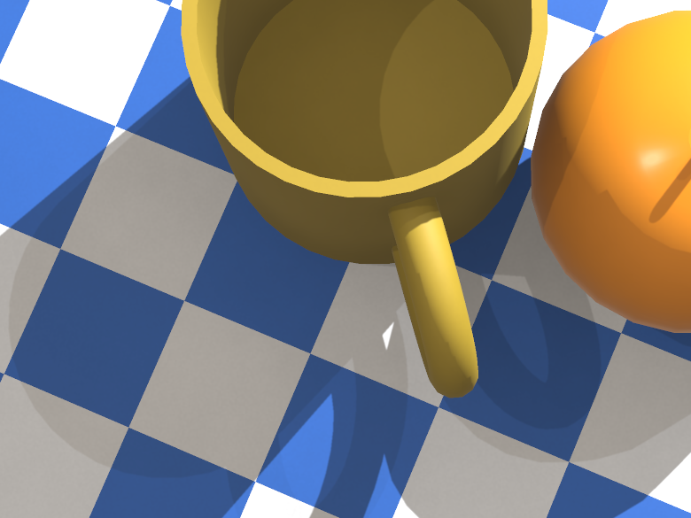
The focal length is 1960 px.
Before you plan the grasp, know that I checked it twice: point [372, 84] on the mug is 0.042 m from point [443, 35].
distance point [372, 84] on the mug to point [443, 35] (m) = 0.042
